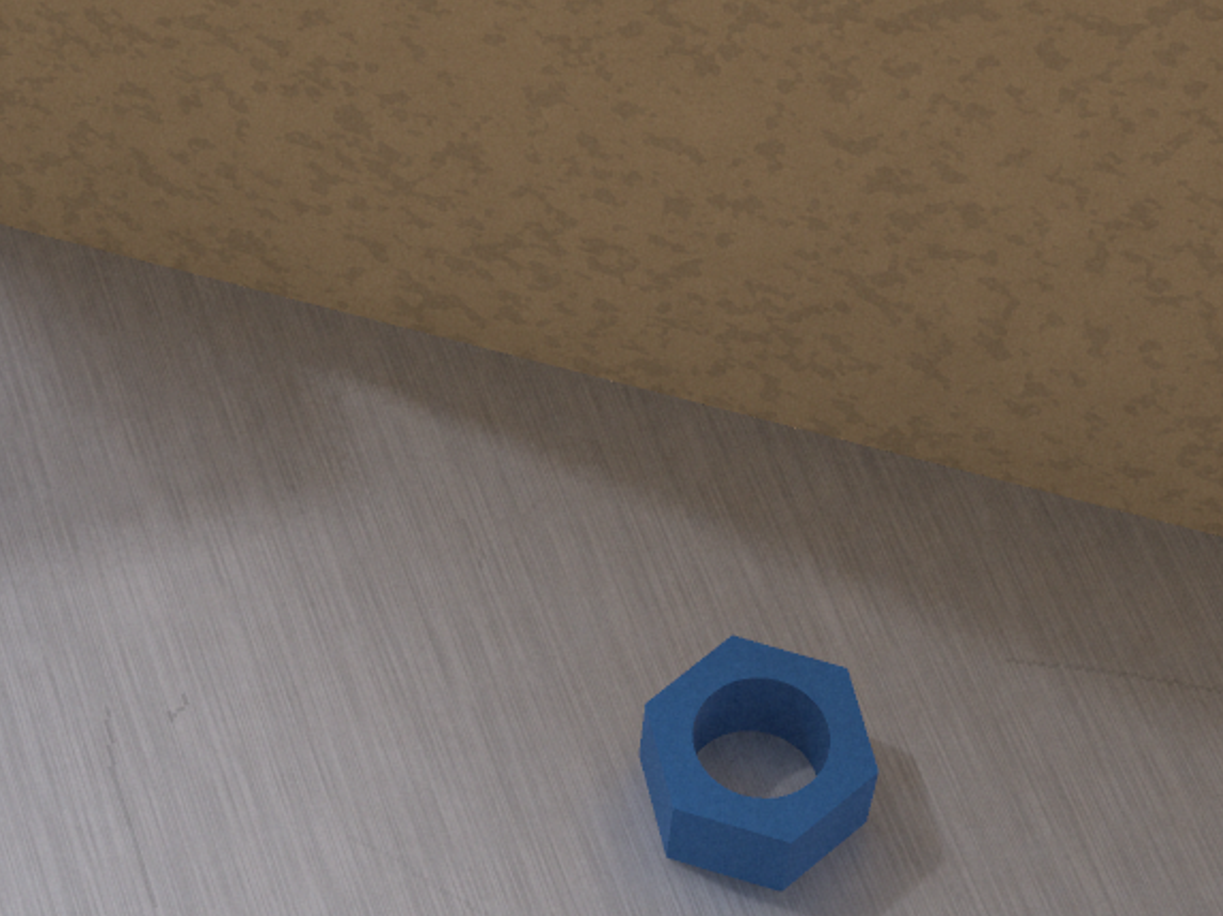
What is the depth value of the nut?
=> Approximately 35.6 cm
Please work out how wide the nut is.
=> Approximately 2.1 cm
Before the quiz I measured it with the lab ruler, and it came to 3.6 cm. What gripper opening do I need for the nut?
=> 3.6 cm
